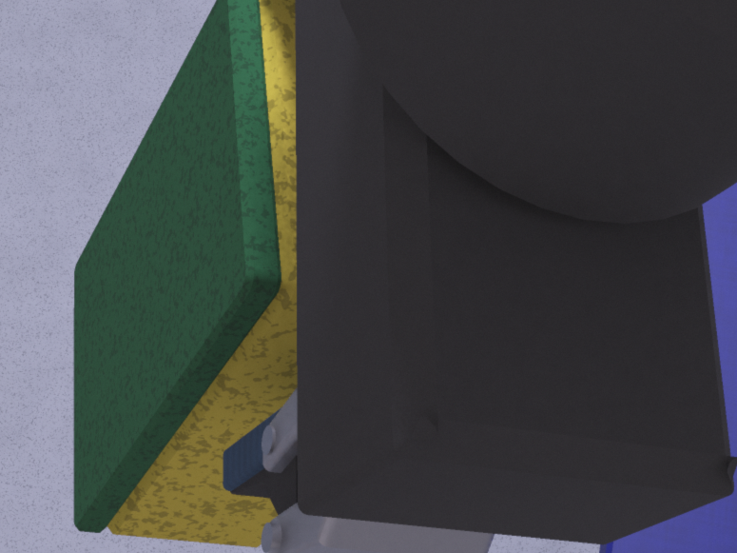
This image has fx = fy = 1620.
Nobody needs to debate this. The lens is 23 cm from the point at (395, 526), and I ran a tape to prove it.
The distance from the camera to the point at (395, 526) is 23 cm.
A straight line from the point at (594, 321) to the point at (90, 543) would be 123 cm long.
